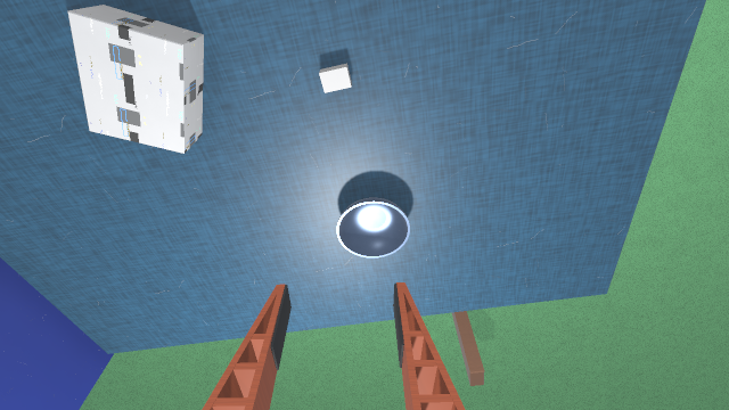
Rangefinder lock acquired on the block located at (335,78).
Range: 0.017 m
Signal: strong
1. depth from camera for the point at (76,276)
Looks like 0.528 m.
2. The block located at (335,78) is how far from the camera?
I think there's been a mix-up: it looks like 0.344 m, not 0.017 m.
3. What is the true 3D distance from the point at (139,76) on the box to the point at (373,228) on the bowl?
They're about 0.307 m apart.
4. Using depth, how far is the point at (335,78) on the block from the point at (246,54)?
It comes to 0.092 m.
